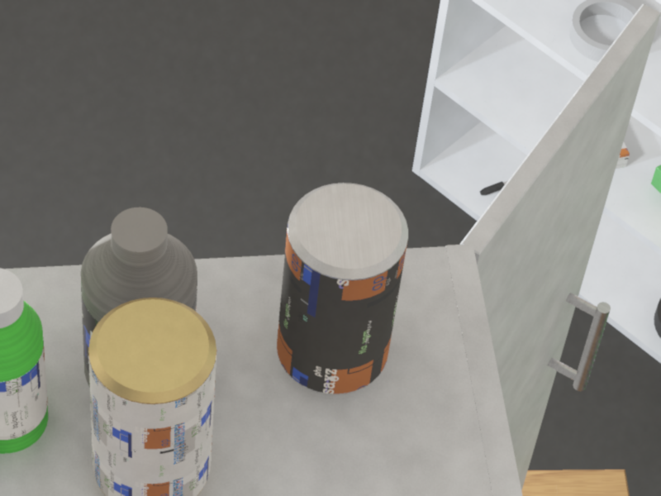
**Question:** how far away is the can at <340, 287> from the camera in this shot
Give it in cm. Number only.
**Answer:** 111

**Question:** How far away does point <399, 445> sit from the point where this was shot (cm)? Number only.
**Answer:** 119

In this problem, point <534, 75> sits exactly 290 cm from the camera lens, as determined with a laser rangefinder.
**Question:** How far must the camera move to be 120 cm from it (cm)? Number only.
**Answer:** 170

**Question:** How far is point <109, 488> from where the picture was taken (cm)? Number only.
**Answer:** 114

